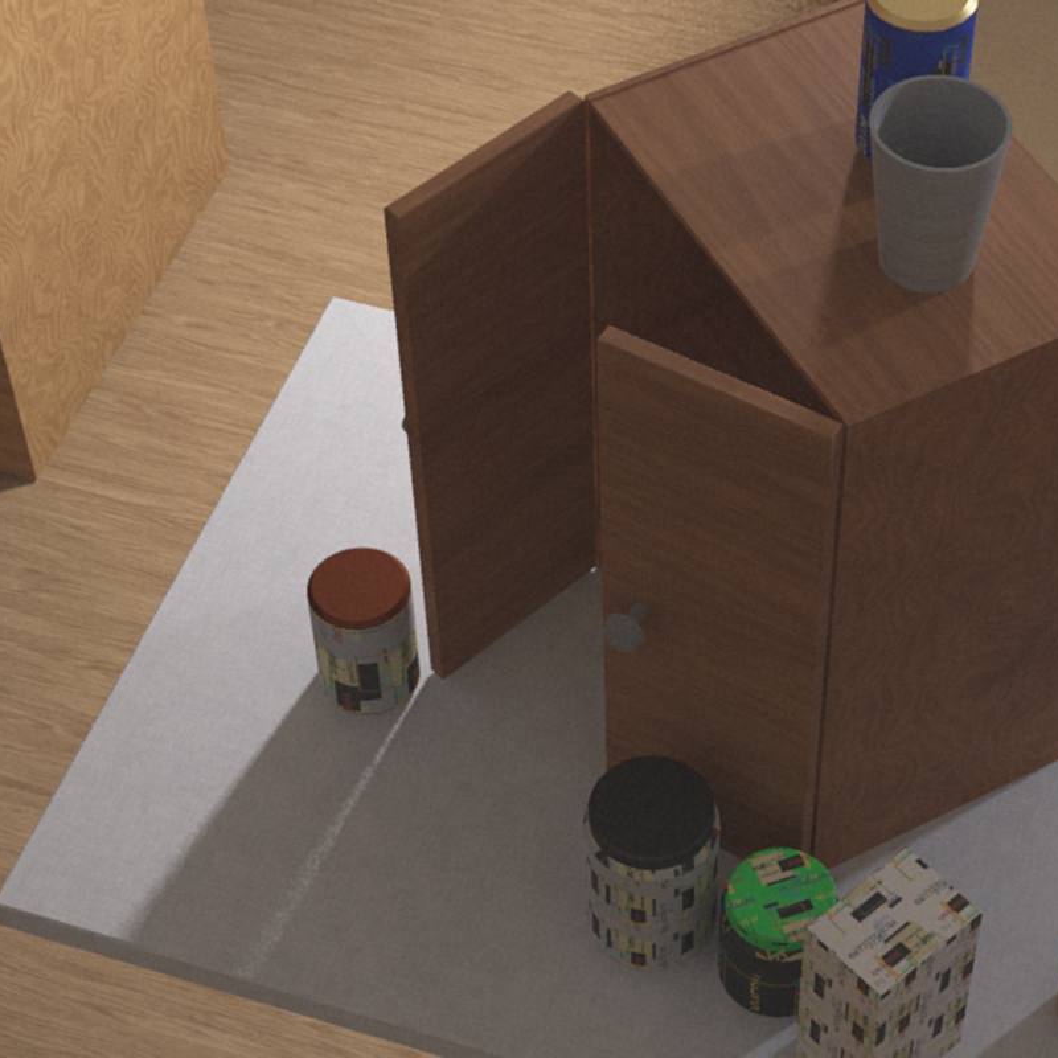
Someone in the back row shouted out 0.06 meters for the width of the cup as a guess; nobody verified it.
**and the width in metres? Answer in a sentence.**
I'd put it at 0.07 meters.

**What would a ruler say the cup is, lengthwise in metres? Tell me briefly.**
Estimated 0.12 meters.

